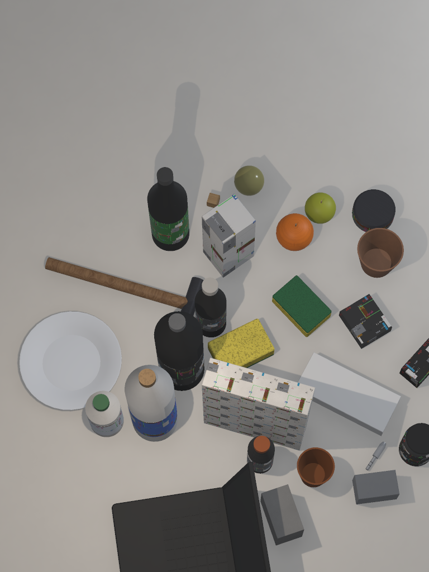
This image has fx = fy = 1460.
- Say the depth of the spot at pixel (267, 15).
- 10.2 feet
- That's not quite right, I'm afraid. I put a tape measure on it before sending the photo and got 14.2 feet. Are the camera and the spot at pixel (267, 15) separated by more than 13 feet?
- yes
